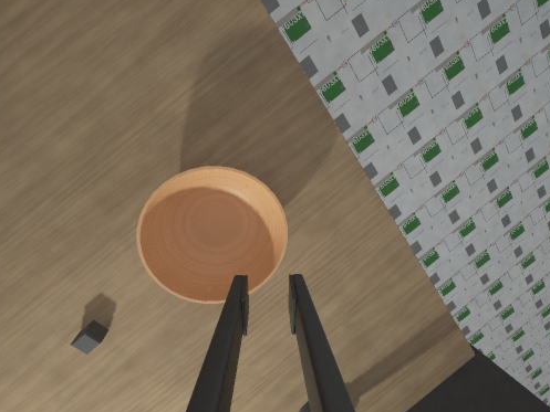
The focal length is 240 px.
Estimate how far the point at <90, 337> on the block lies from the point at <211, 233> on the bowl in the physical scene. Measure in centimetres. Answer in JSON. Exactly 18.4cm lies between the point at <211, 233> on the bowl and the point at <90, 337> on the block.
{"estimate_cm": 18.4}
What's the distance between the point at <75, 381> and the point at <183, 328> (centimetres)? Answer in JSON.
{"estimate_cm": 15.1}
